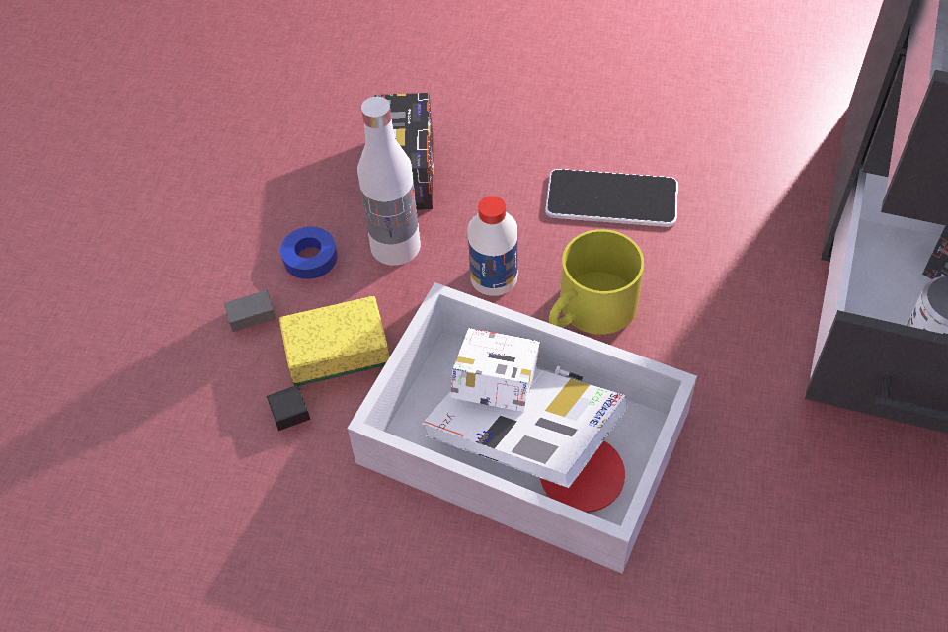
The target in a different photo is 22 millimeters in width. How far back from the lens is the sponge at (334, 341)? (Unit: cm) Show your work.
True span ~ 10.9 cm
Endpoints: (286, 352), (383, 329)
Span in the image = sqrt((383 - 286)**2 + (352 - 329)**2) = 100 px
Focal length ~ 1130 px
Distance from the camera = focal length * true span / span in the image = 1130 * 10.9 / 100 = 123.2 cm
